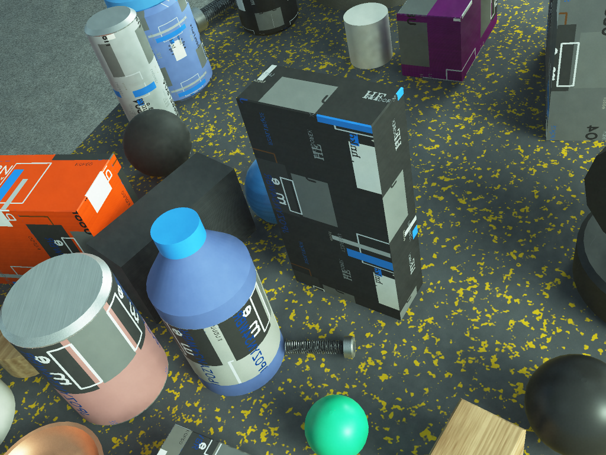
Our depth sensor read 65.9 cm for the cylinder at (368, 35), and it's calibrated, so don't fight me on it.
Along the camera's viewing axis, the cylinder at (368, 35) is 65.9 cm out.
